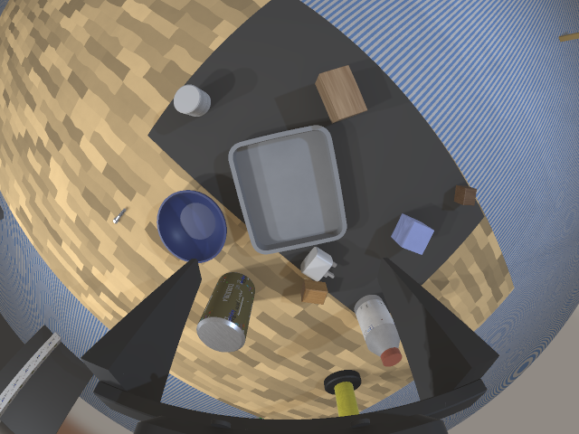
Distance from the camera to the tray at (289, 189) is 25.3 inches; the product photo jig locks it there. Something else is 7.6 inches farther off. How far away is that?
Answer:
32.9 inches
